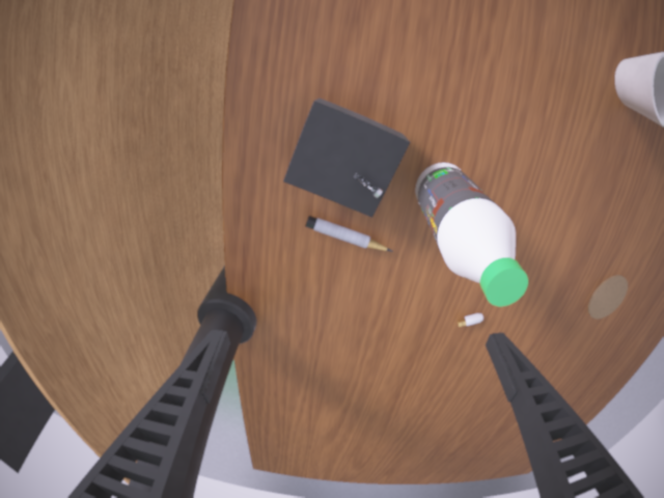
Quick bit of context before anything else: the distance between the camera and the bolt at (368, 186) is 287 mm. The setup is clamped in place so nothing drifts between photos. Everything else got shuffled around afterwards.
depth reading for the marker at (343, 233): 362 mm
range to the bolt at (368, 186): 287 mm
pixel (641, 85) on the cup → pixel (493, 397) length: 577 mm
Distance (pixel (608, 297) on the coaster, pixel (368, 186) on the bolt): 464 mm
